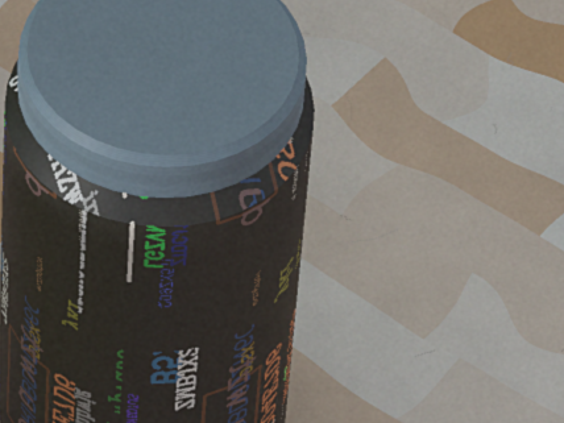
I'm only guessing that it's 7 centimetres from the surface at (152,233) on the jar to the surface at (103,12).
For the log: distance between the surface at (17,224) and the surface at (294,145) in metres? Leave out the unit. 0.07
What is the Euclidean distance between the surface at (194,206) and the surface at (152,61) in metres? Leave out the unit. 0.04
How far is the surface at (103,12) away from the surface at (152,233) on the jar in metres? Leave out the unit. 0.05
